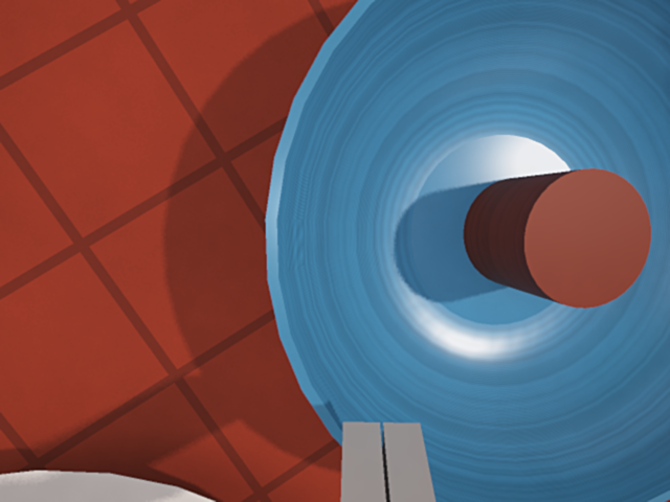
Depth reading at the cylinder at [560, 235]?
13.8cm
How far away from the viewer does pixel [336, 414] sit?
13.2cm
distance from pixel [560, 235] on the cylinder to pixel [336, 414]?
8.6cm
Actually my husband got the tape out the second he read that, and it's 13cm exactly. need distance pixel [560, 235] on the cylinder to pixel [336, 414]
13cm
